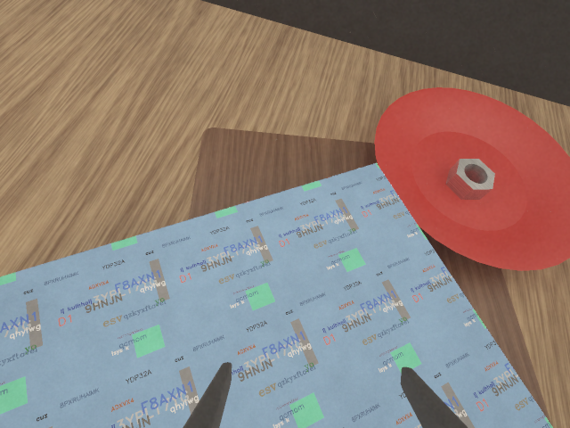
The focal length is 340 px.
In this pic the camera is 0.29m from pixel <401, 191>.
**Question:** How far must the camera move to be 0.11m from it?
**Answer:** 0.18m.

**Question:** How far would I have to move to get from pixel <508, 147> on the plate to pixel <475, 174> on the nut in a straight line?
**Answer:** 0.068m.

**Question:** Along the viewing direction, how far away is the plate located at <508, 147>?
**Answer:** 0.349m.

